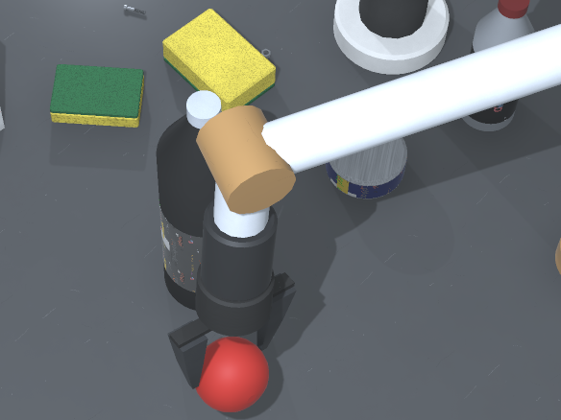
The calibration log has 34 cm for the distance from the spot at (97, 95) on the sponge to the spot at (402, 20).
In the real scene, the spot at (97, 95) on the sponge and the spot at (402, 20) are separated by 34 cm, point to point.
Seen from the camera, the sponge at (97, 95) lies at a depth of 168 cm.
